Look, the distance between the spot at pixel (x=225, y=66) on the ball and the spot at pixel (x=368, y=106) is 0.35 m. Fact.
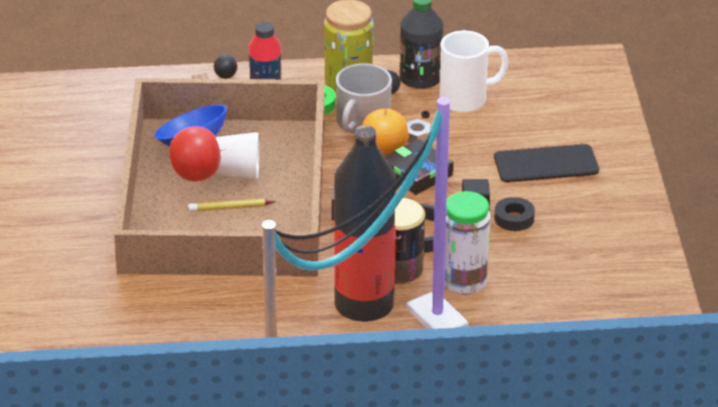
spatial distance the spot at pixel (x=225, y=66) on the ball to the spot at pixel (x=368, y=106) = 0.35 m
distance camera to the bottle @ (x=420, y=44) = 5.71 m
